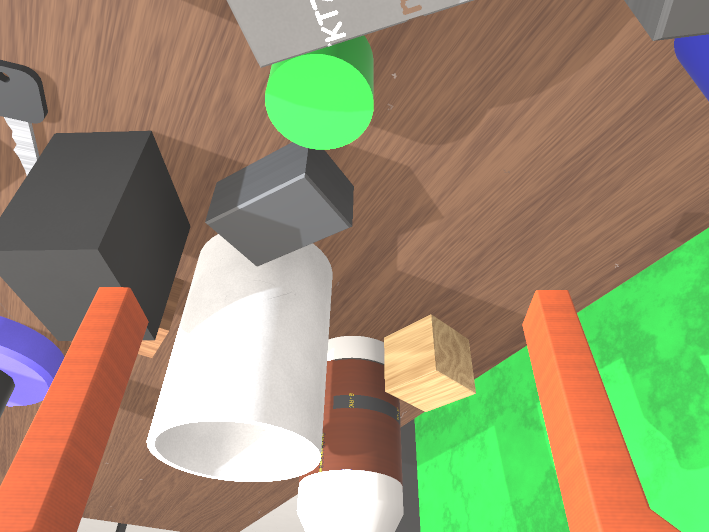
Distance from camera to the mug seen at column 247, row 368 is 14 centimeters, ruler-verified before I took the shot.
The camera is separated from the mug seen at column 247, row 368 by 14 centimeters.
